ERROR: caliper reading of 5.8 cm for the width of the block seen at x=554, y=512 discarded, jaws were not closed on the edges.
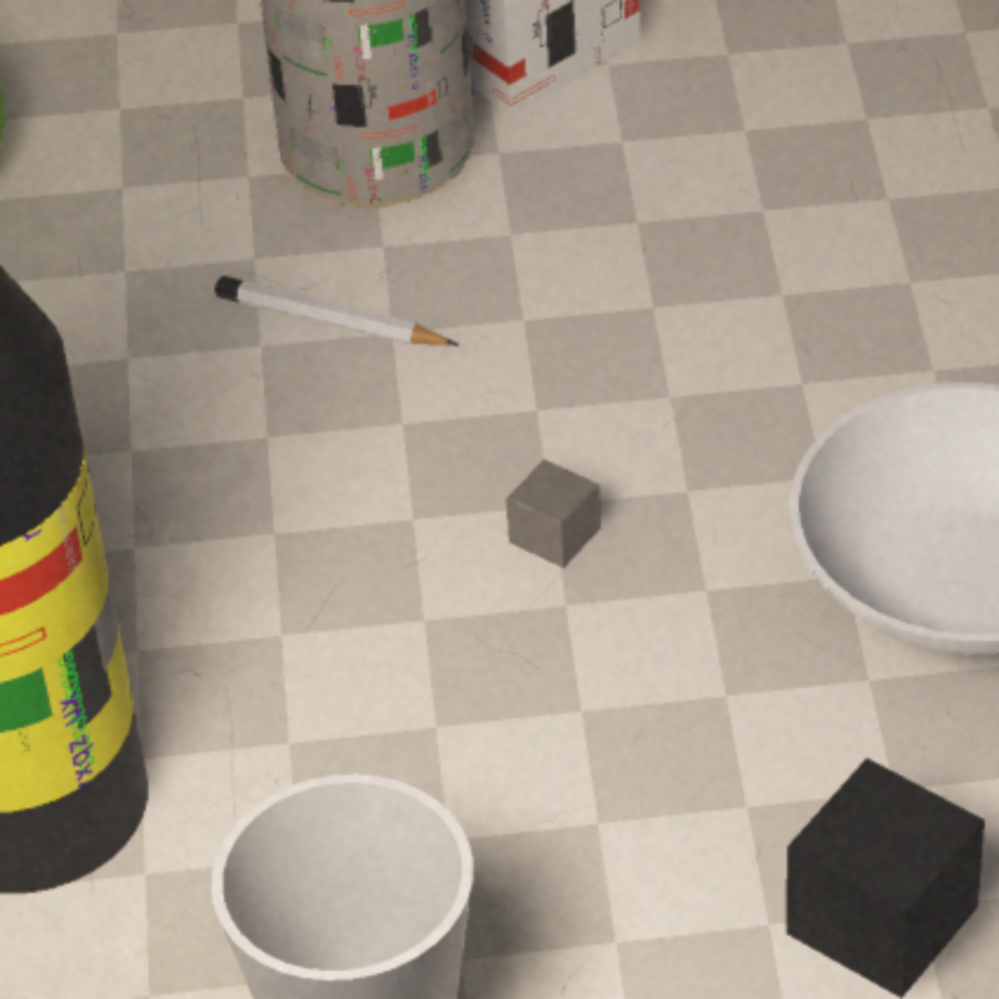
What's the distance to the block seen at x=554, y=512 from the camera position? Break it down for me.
Physical size ≈ 3.2 cm
Endpoints: (512, 494), (595, 533)
Size in pixels = √((595 − 512)² + (533 − 494)²) = 92 px
Focal length ≈ 3480 px
Depth = focal length × physical size / size in pixels = 3480 × 3.2 / 92 = 121.0 cm
